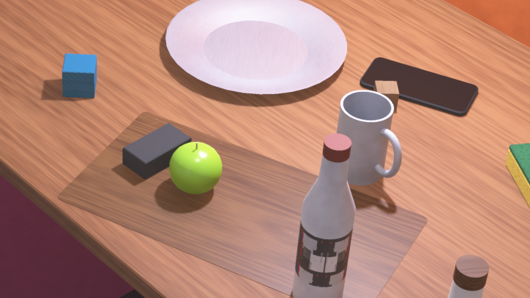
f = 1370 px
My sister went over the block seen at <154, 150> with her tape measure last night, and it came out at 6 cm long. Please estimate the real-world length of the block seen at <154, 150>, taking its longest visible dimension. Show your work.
True span ≈ 6.0 cm (from the question)
So the length is 6.0 cm.
